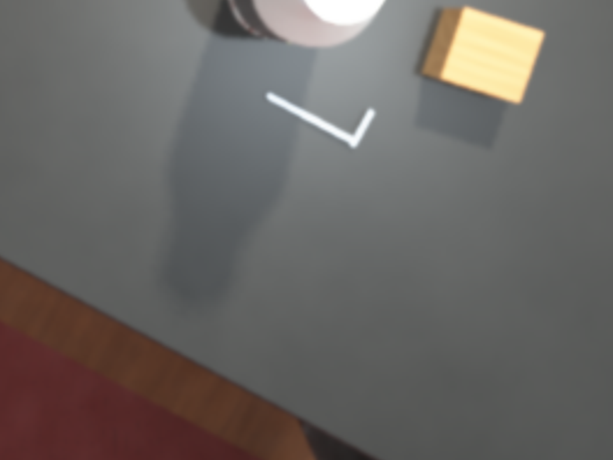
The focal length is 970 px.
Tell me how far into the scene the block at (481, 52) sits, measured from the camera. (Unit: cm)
roughly 46 centimetres
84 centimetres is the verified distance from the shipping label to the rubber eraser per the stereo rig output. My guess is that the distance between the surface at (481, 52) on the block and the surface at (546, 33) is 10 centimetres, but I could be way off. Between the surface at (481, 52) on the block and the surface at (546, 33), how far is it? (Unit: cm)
roughly 5 centimetres
